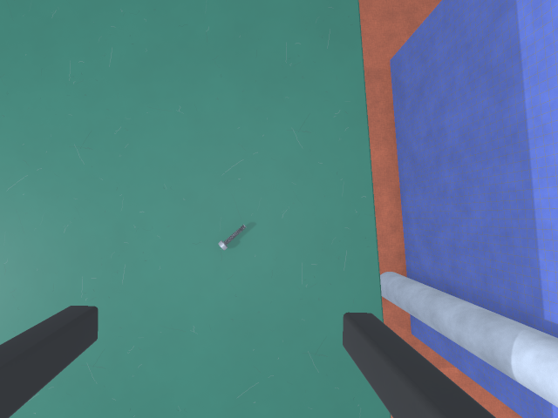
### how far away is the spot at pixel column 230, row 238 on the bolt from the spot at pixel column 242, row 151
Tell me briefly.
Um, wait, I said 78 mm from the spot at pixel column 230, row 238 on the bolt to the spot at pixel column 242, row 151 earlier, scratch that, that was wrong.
105 mm

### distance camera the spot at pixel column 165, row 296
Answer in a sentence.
The camera is 402 mm from the spot at pixel column 165, row 296.

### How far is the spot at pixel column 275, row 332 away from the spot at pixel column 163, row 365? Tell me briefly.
roughly 141 mm

